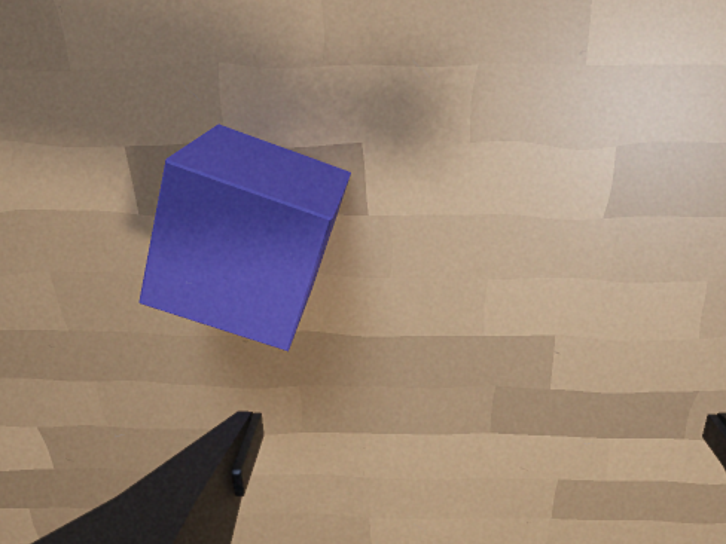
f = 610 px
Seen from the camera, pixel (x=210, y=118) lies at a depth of 236 millimeters.
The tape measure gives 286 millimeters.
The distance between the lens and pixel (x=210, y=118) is 286 millimeters.
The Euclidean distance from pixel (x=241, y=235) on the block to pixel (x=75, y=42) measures 124 millimeters.
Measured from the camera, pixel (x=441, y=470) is 363 millimeters away.
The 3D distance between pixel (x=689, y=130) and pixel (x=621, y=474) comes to 205 millimeters.
